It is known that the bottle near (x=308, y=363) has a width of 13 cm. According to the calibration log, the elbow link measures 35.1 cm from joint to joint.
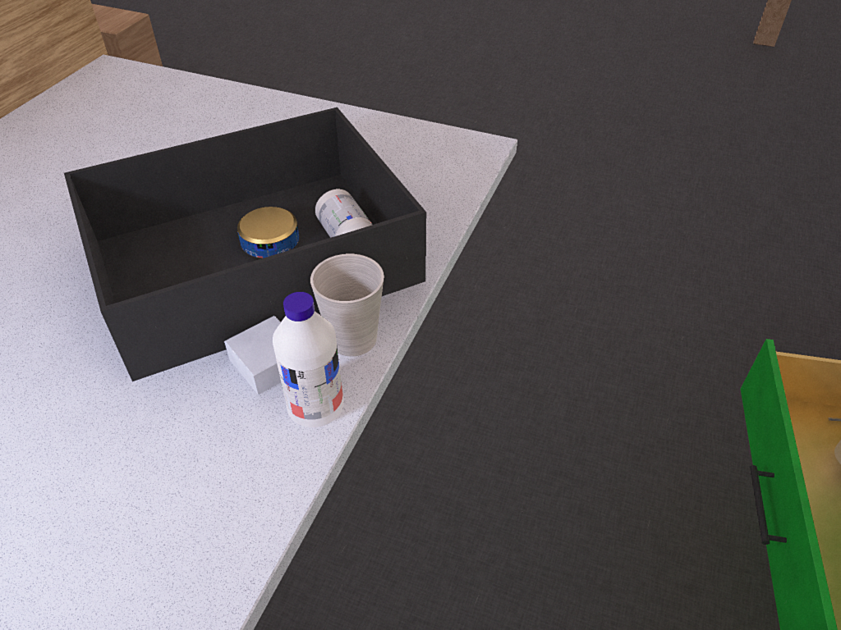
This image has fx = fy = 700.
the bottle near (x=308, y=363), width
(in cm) 13 cm
